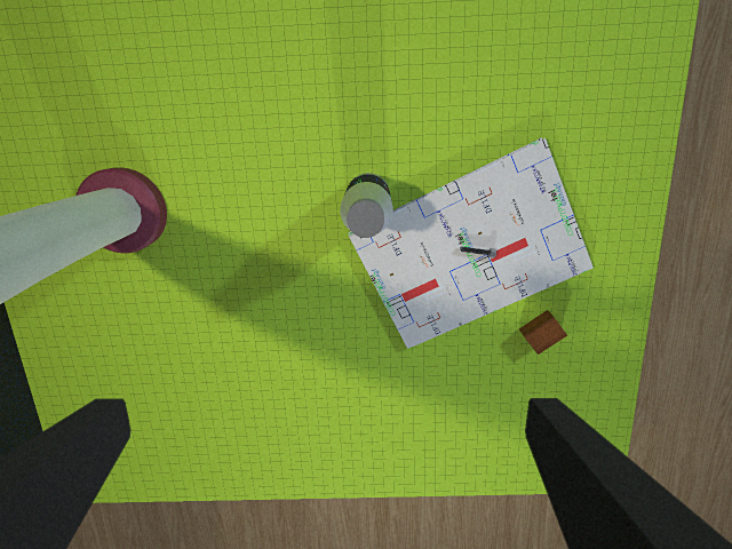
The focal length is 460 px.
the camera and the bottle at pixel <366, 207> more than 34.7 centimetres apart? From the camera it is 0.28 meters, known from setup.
no

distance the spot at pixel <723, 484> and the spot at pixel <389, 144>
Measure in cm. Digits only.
139.5

